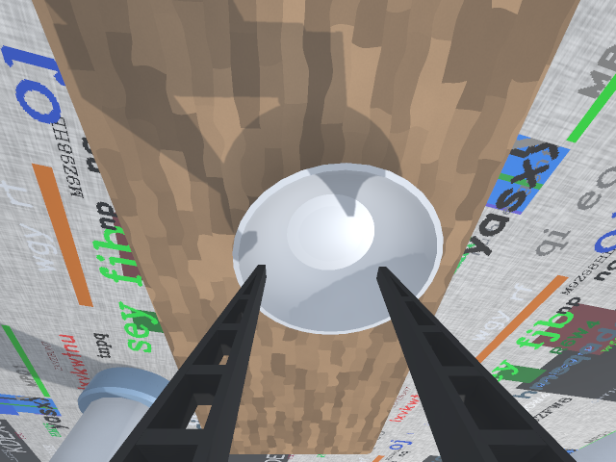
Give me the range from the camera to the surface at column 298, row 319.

150mm

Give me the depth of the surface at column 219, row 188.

141mm

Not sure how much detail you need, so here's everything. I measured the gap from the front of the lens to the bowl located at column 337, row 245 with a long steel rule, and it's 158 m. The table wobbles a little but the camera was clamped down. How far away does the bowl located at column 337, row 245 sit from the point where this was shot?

I think there's been a mix-up: it looks like 158mm, not 158 m.

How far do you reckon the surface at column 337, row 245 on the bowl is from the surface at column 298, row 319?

55mm

